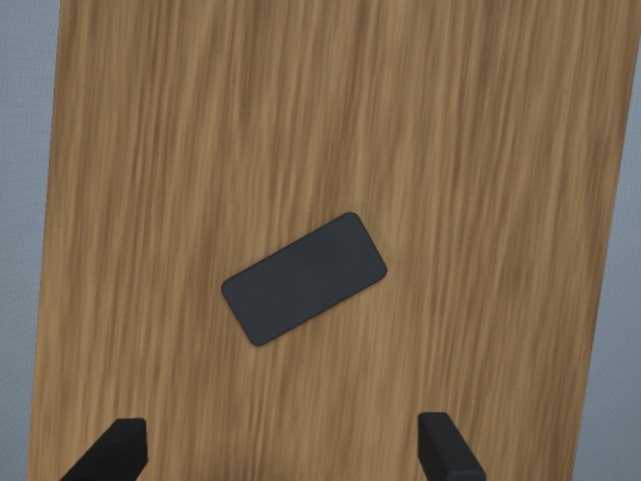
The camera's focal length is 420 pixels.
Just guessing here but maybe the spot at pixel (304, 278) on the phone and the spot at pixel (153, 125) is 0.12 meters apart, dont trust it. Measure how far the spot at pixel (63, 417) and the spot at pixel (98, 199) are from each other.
0.212 meters
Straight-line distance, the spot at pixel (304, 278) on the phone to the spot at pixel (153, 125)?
0.198 meters
